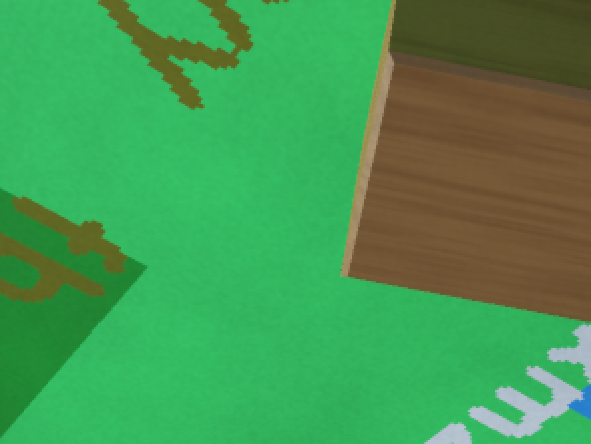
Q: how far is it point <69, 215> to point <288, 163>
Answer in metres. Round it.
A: About 0.03 meters.
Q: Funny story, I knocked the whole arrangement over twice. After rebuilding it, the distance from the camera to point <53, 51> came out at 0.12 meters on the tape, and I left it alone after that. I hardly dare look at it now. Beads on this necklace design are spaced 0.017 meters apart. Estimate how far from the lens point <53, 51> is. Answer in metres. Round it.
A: 0.12 meters.
